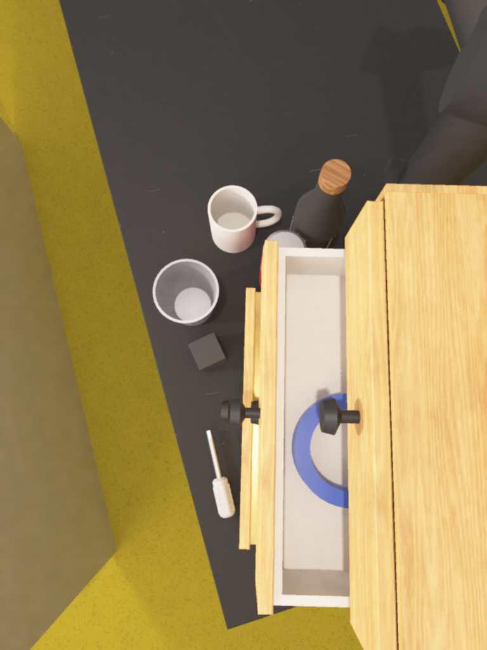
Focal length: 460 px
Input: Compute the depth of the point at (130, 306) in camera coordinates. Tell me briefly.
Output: I'd estimate 140.7 cm.
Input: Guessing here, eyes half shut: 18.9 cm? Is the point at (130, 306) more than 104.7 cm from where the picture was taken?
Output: yes
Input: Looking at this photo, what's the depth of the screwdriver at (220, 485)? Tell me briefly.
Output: I'd estimate 60.2 cm.
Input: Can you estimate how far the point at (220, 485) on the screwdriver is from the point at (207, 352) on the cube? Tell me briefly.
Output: Somewhere around 17.7 cm.
